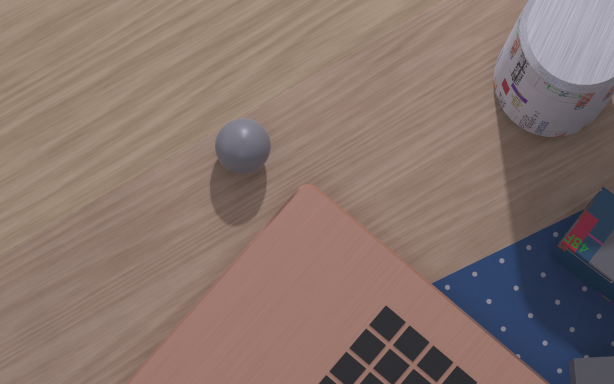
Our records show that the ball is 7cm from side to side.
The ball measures 7cm across.
